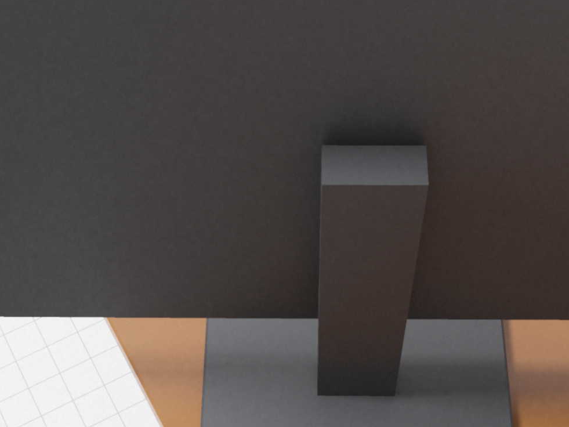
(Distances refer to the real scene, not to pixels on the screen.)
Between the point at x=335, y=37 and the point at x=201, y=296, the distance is 269 mm.
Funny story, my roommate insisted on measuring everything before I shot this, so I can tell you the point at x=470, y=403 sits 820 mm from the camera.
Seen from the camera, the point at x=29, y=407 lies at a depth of 1630 mm.
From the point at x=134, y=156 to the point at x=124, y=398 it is 1061 mm.
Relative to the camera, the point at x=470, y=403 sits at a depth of 820 mm.
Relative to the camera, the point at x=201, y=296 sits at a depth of 758 mm.
